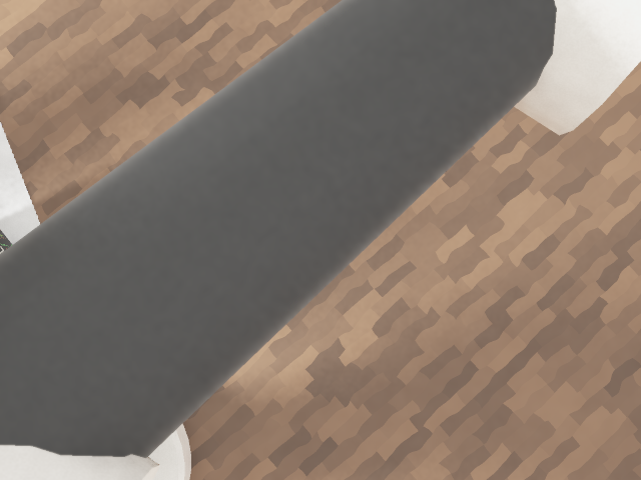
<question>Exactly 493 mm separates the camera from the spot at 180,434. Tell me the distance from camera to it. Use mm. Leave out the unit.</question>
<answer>493</answer>
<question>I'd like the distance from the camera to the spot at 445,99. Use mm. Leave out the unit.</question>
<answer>231</answer>
